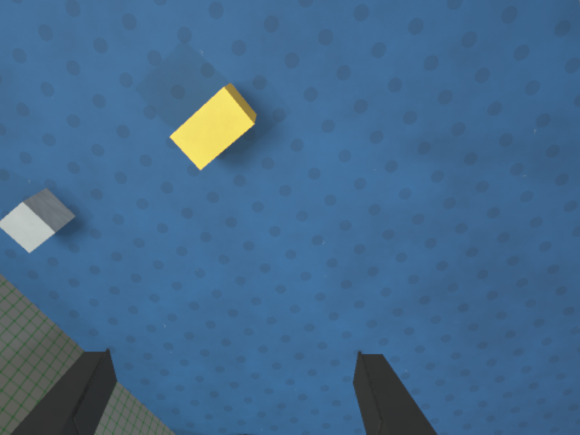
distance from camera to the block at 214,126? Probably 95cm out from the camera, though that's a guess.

29.3cm

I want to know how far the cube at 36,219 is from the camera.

33.2cm

